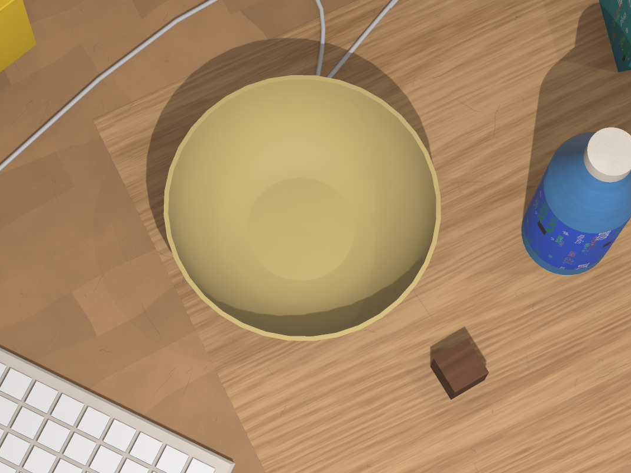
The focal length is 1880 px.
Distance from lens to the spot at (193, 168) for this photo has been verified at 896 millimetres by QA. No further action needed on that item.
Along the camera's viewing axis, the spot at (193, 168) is 896 millimetres out.
